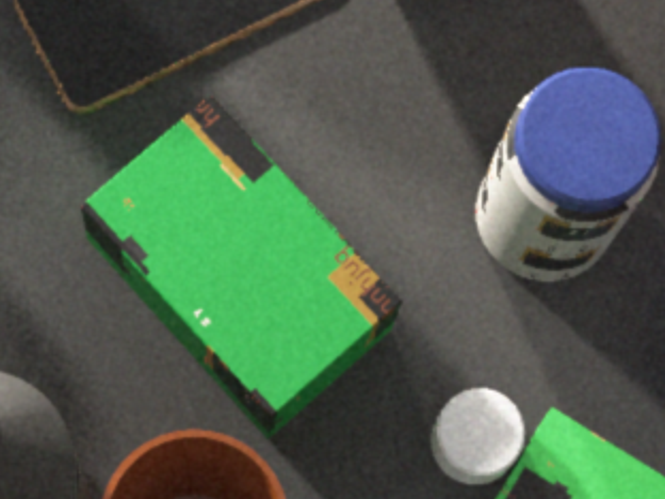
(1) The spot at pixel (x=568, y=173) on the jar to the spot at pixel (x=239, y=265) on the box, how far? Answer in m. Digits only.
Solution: 0.158
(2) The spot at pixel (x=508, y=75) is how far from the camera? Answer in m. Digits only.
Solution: 1.157
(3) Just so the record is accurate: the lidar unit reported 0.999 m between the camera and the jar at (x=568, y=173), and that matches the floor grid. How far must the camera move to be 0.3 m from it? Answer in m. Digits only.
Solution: 0.699
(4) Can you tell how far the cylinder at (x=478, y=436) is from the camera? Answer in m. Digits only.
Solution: 1.084
